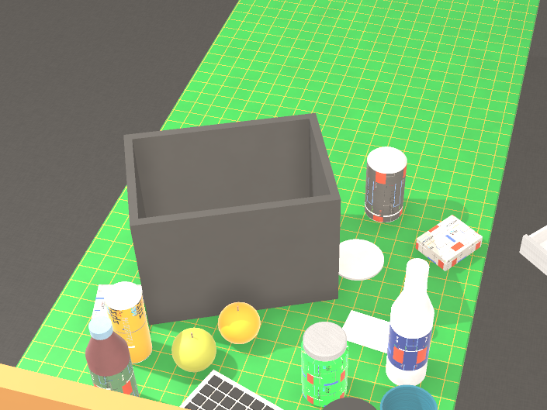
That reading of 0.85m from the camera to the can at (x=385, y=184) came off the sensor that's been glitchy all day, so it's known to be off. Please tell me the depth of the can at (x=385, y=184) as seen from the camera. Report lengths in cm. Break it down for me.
Real size ≈ 6.4 cm
Edge pixels: (366, 182), (404, 186)
Apparent size = √((404 - 366)² + (186 - 182)²) = 38 px
Focal length ≈ 960 px
Depth = focal length · real size / apparent size = 960 · 6.4 / 38 = 161.7 cm
